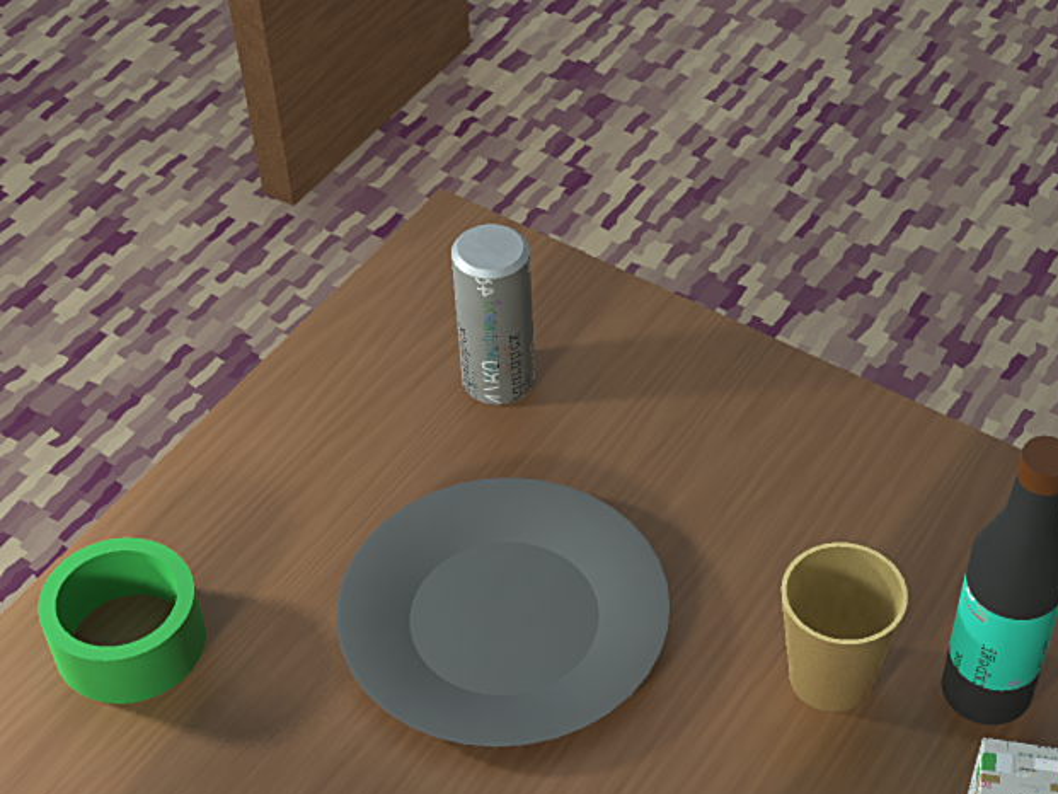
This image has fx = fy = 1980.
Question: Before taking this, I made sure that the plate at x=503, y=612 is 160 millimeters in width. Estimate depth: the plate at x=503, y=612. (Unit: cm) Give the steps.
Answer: Physical size ≈ 16.0 cm (as stated)
Edge pixels: (338, 611), (668, 611)
Size in pixels = 668 − 338 = 330 px
Depth = focal length × physical size ÷ size in pixels = 1980 × 16.0 ÷ 330 = 96.0 cm
